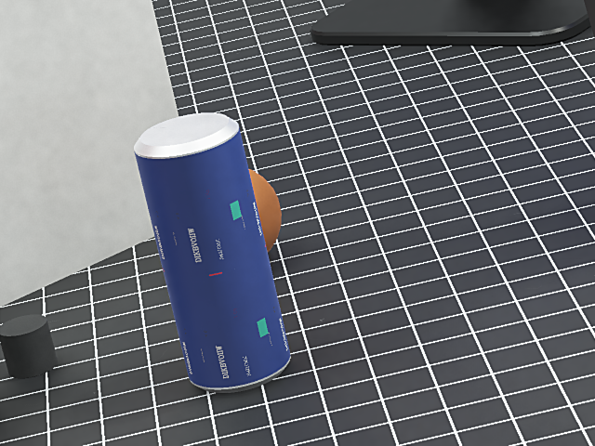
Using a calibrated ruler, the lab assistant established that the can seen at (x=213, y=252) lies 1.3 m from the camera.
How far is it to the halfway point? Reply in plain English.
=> That comes to 0.65 m.
